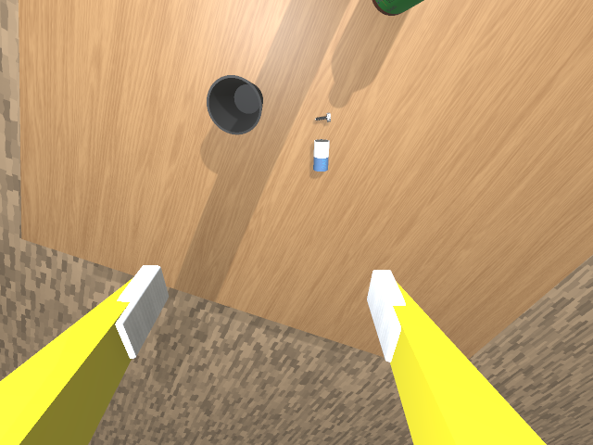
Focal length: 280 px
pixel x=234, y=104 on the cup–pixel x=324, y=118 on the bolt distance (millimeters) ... 147
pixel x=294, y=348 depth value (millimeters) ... 1873
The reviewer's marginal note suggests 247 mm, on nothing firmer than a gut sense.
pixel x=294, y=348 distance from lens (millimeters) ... 1873
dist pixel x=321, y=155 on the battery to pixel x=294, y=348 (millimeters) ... 1709
